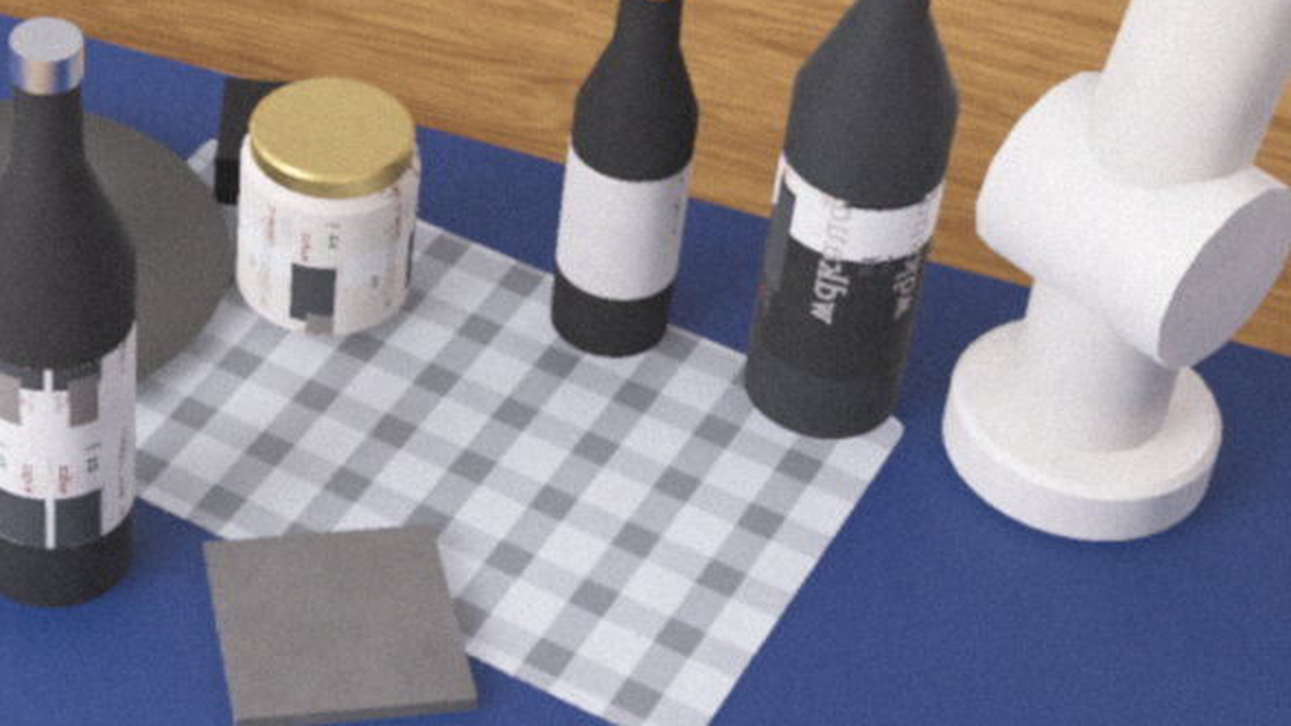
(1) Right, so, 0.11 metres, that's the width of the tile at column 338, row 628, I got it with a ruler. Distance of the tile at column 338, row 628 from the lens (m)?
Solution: The camera is 1.49 metres from the tile at column 338, row 628.
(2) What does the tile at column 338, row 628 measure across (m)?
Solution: The stated value is 0.11 metres.
